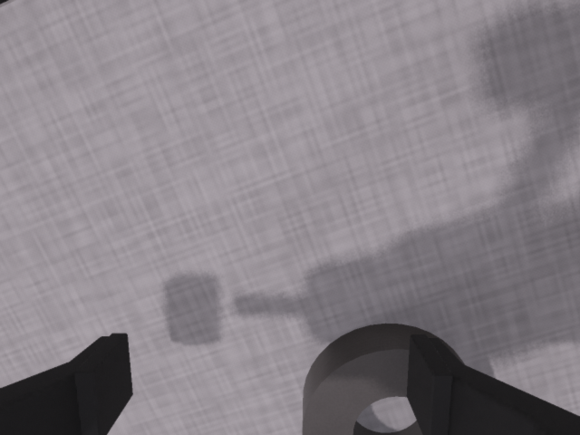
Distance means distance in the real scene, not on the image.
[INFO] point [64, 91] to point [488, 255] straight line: 16.8cm.
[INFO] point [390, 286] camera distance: 15.5cm.
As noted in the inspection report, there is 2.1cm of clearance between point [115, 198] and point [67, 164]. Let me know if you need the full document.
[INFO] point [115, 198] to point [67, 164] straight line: 2.1cm.
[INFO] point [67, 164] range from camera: 14.7cm.
